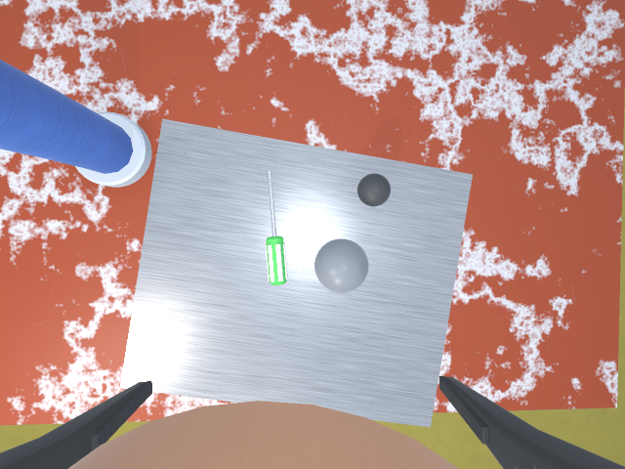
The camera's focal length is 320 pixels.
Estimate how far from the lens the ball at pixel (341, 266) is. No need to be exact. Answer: ~36 cm
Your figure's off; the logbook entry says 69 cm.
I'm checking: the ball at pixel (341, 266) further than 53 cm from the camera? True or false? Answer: true
